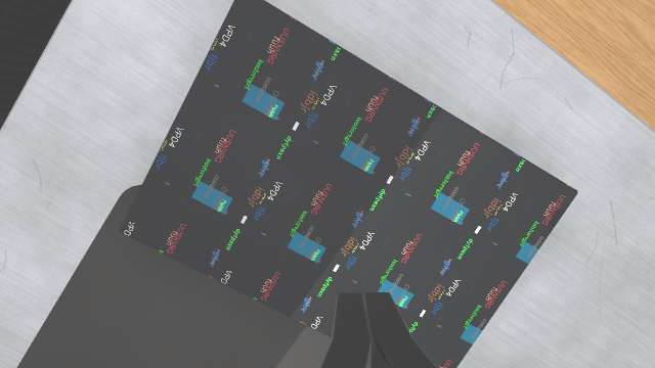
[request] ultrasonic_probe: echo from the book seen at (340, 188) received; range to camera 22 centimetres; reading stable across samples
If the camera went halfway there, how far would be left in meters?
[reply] 0.11 metres
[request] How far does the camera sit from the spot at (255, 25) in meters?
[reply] 0.202 metres
